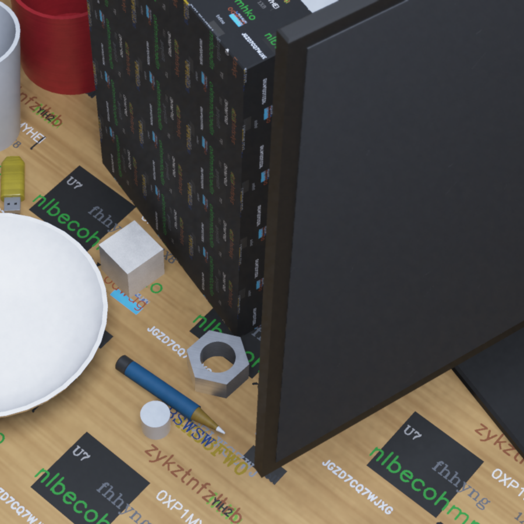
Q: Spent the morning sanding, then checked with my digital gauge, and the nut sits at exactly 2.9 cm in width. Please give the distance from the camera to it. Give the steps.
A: Real size = 2.9 cm (as stated)
Edges: (190, 373), (246, 355)
Apparent size = √((246 − 190)² + (373 − 355)²) = 59 px
Focal length ≈ 1580 px
Depth = focal length × real size / apparent size = 1580 × 2.9 / 59 = 77.7 cm
